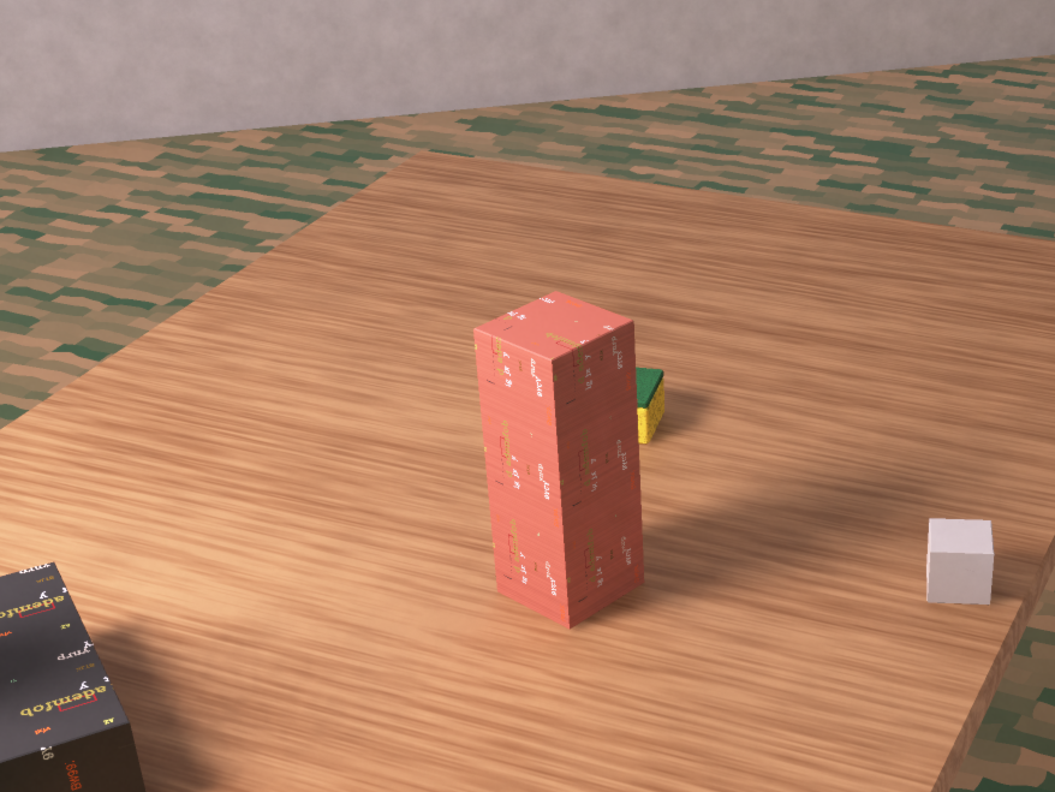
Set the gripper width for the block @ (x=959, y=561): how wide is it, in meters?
approx. 0.044 meters

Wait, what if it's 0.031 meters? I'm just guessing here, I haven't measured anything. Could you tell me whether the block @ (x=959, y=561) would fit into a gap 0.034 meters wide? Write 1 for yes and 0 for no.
0

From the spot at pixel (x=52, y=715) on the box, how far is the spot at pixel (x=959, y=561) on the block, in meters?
approx. 0.582 meters

